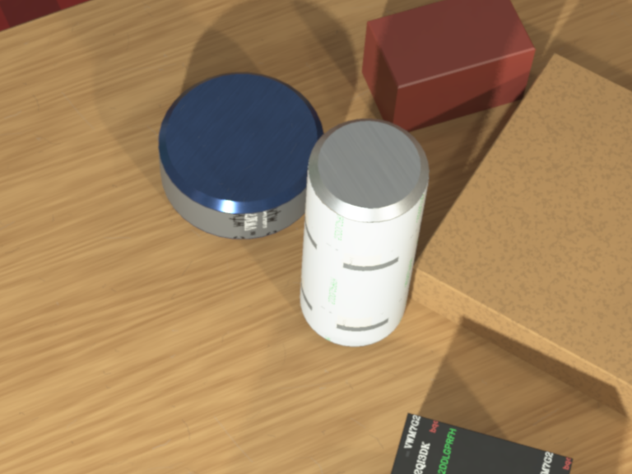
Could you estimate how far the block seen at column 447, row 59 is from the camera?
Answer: around 34.8 inches
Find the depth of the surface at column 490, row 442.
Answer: around 30.6 inches
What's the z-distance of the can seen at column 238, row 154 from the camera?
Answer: around 34.1 inches
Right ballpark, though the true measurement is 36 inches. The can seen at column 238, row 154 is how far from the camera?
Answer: 36 inches
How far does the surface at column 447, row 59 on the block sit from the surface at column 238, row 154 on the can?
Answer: around 4.9 inches
